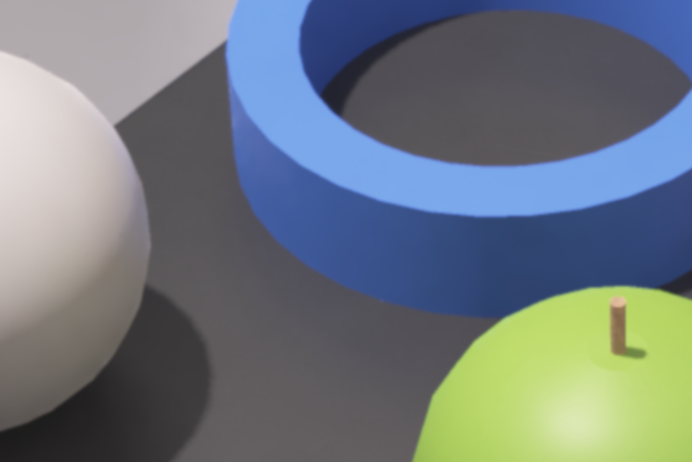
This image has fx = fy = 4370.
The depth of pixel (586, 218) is 769 millimeters.
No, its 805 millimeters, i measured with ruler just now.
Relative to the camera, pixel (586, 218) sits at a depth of 805 millimeters.
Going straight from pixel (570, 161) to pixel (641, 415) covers 115 millimeters.
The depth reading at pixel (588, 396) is 709 millimeters.
